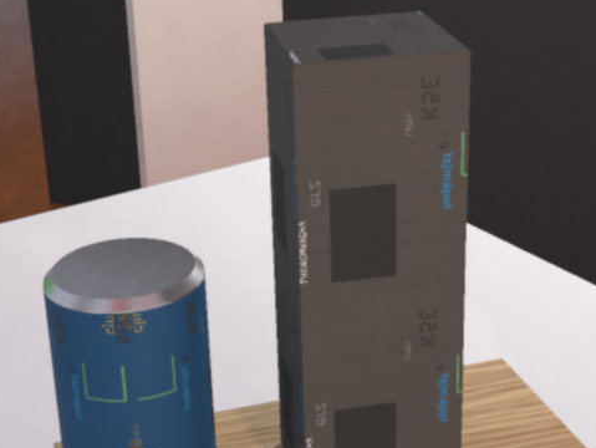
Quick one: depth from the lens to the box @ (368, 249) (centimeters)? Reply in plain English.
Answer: It's about 52cm away.
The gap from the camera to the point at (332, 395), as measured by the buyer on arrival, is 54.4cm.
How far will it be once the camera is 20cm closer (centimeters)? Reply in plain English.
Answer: Going by the figure you gave, it's 34.4cm.
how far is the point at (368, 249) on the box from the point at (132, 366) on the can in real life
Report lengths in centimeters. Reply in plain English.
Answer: I get 11.8cm.
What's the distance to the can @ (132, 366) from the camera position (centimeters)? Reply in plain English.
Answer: The depth is 54.7cm.
